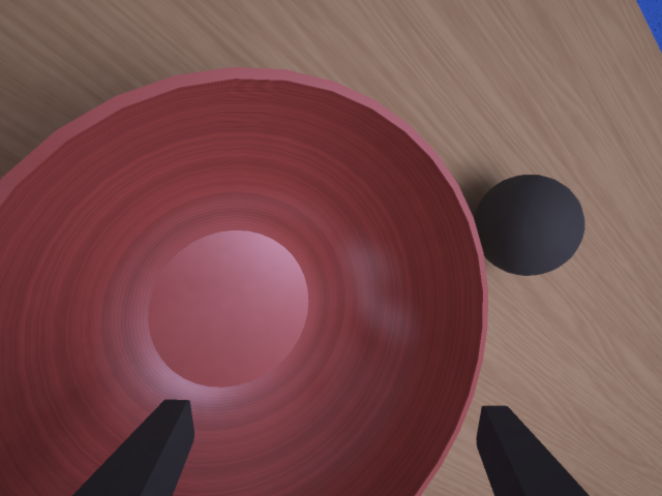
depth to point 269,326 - 7.9 inches
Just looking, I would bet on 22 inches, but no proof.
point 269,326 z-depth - 7.9 inches
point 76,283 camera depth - 5.8 inches
